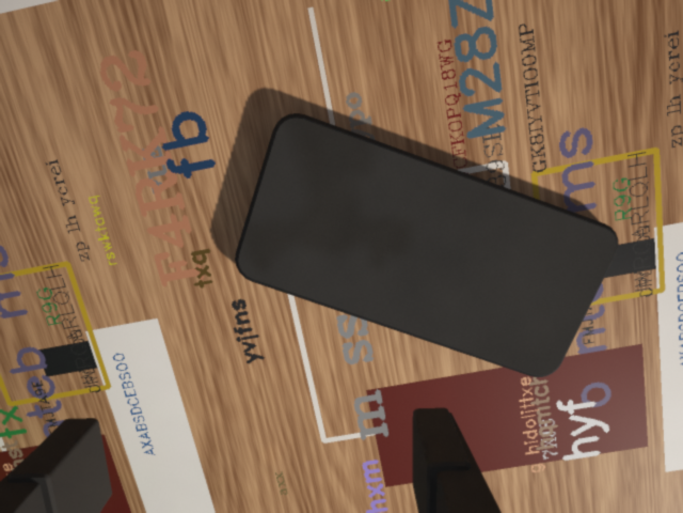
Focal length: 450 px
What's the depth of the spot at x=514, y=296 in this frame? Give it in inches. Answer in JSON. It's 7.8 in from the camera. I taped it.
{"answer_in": 7.8}
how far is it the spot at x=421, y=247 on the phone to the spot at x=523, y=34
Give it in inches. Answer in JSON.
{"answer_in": 3.7}
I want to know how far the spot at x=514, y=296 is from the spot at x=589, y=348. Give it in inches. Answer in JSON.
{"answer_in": 1.9}
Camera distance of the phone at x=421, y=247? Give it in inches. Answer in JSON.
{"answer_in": 7.6}
